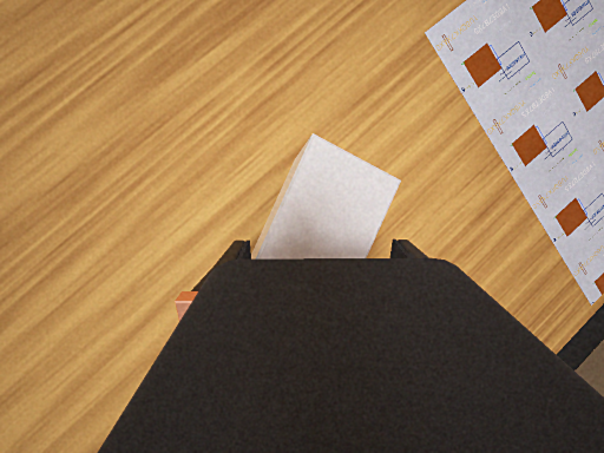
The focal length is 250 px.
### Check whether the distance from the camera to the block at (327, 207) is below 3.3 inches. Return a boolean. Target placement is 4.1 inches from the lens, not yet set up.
false

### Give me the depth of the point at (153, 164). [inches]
6.9

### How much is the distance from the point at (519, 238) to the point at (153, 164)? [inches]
12.1

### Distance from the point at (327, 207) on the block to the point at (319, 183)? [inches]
0.5

